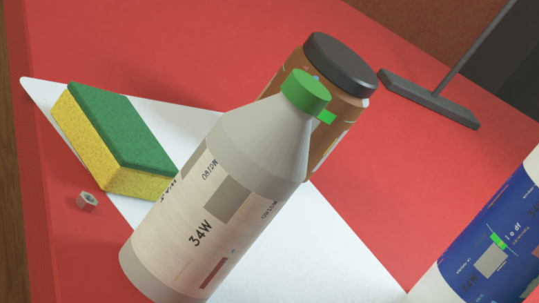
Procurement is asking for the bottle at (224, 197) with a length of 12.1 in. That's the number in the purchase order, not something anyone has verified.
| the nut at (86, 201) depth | 38.4 in |
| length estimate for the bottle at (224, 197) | 6.9 in |
